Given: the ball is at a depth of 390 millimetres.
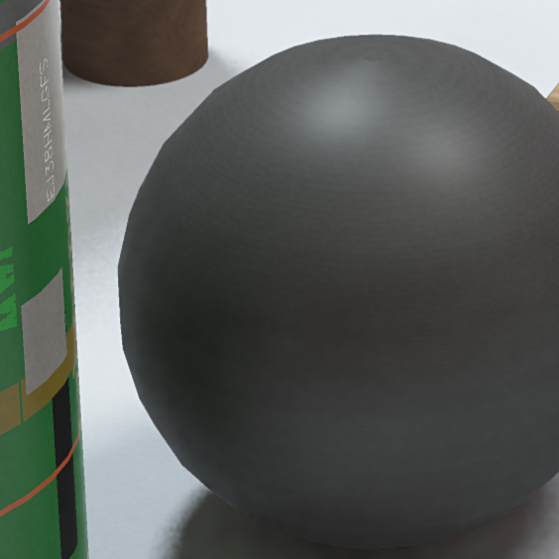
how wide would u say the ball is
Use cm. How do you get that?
Distance = 39.0 cm (your figure)
Opposite edges: (193, 474), (556, 110)
Size in pixels = sqrt((556 - 193)^2 + (474 - 110)^2) = 514 px
Focal length: about 3100 px
True size = distance * size in pixels / focal length = 39.0 * 514 / 3100 = 6.5 cm
